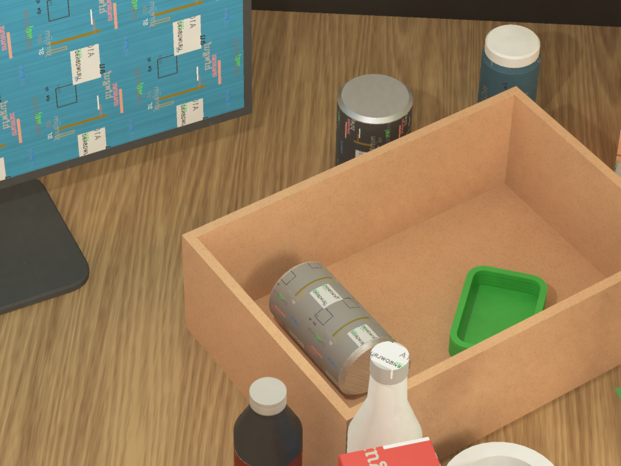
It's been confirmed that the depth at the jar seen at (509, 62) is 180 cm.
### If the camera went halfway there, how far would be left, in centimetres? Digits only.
90

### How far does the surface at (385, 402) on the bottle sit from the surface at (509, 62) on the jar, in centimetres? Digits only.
50

